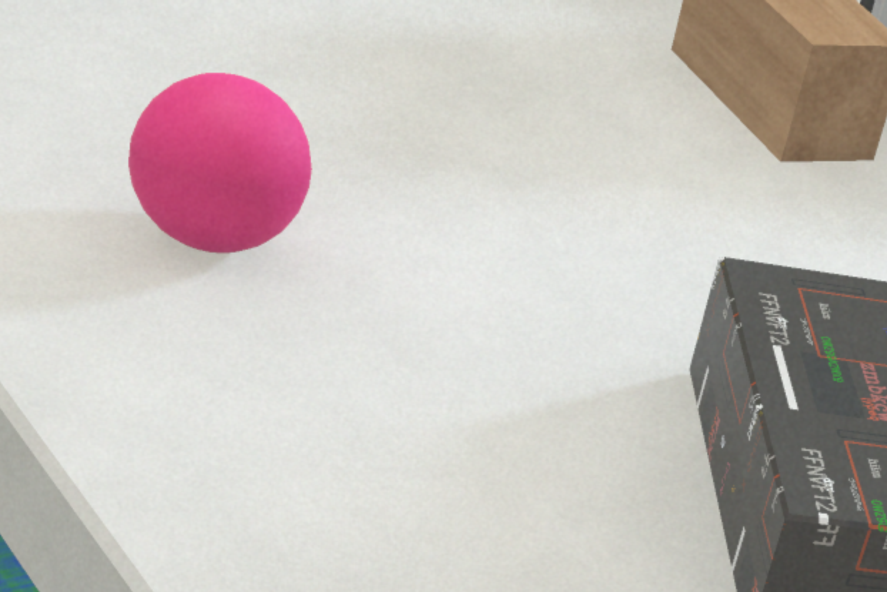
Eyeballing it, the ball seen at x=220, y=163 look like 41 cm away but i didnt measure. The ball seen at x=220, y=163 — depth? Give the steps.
Physical size ≈ 3.5 cm
Opposite edges: (129, 162), (310, 162)
Size in pixels = 310 - 129 = 181 px
Focal length ≈ 2240 px
Depth = focal length * physical size / size in pixels = 2240 * 3.5 / 181 = 43.3 cm
